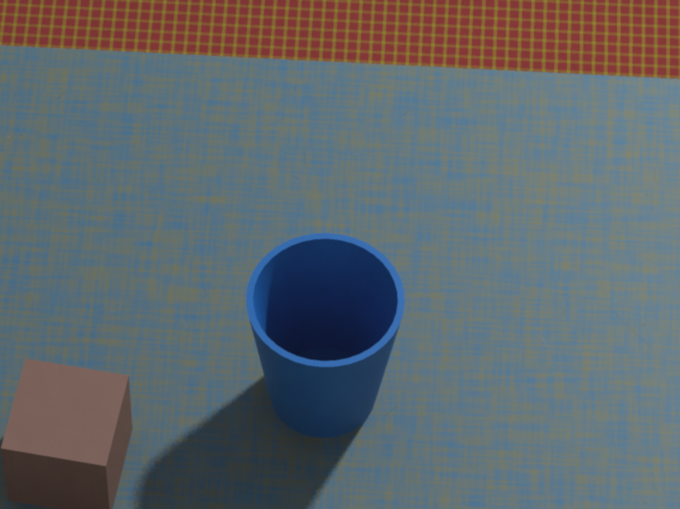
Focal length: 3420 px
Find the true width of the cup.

Approx. 0.2ft

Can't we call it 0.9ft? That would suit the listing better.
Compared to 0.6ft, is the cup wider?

No

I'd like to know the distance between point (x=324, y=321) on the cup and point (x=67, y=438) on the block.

Approx. 0.4ft

